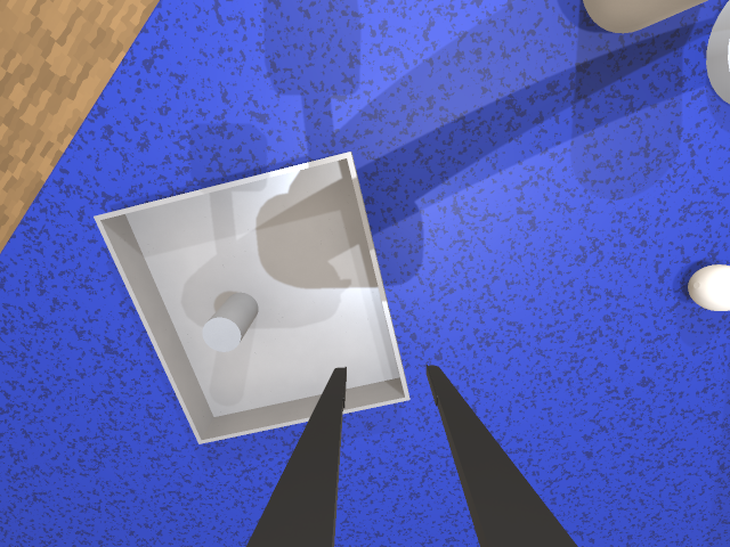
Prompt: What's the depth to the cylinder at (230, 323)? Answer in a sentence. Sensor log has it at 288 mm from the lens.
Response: The depth is 288 mm.

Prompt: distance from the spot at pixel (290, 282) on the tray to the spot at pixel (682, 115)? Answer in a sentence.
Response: I get 344 mm.

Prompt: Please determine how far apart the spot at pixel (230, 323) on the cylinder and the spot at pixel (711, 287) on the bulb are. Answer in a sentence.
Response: It comes to 387 mm.

